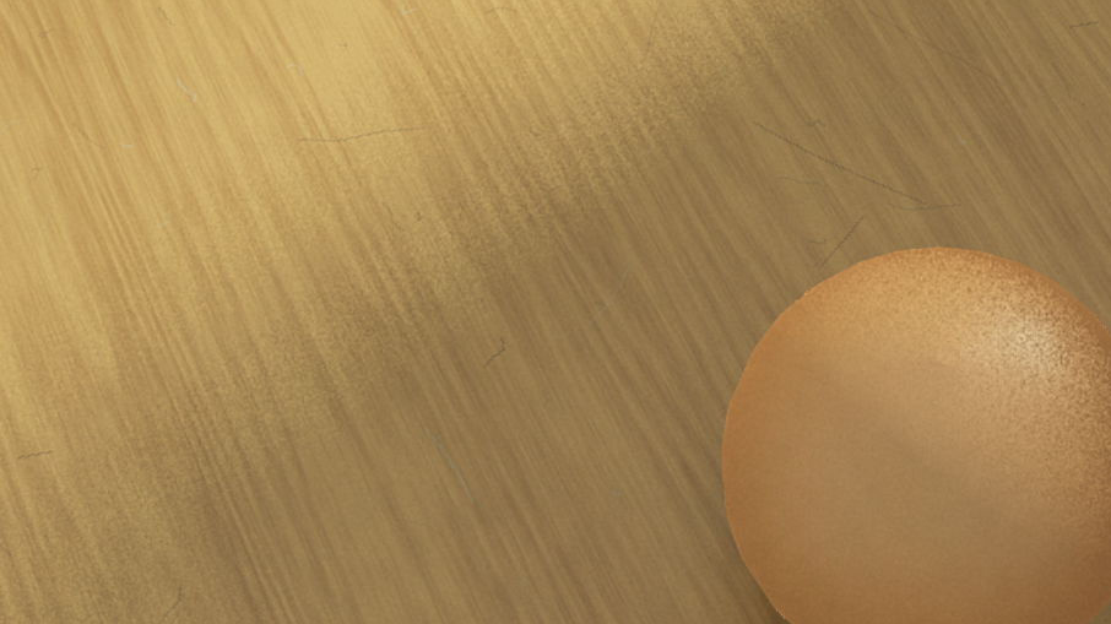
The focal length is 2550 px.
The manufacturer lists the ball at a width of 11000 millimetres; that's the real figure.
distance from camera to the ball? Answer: 306 millimetres.
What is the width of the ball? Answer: 11000 millimetres can't be right. It looks like about 55 millimetres.
